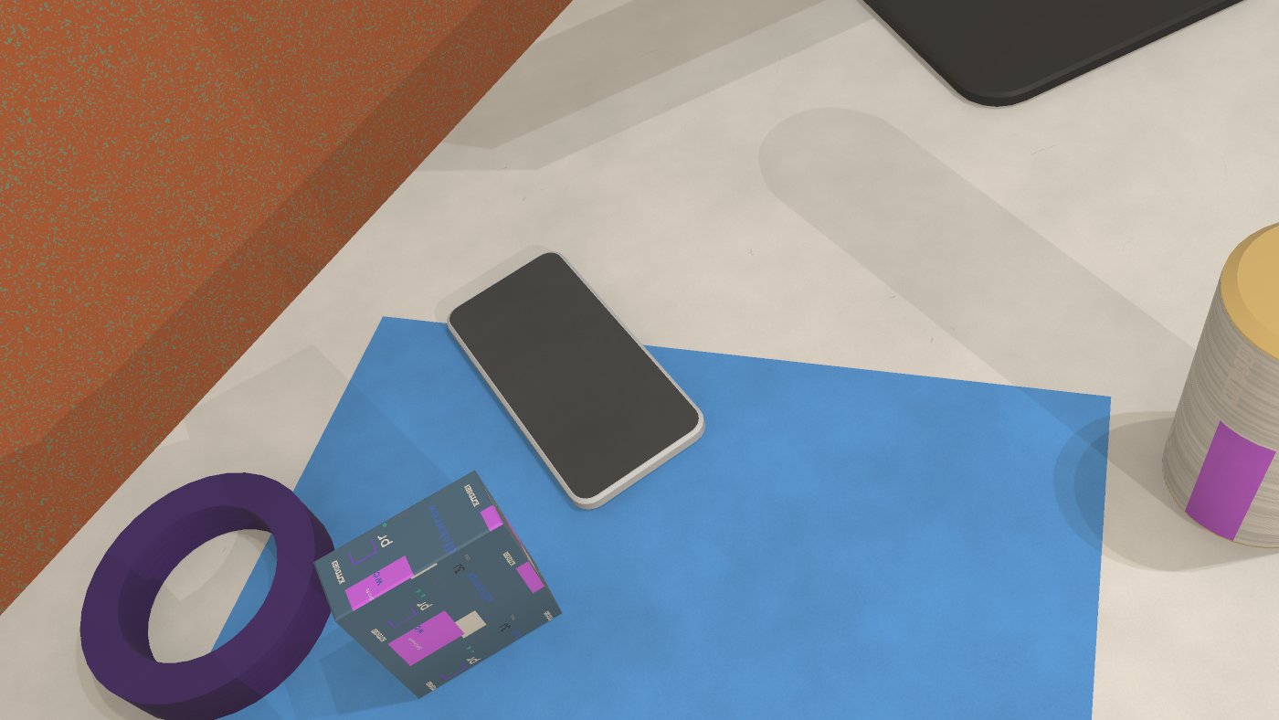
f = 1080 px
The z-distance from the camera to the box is 0.41 m.
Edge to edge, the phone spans 0.07 m.
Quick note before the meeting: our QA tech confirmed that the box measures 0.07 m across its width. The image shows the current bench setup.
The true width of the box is 0.07 m.
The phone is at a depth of 0.52 m.
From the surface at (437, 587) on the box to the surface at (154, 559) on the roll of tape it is 0.18 m.
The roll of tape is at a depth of 0.51 m.
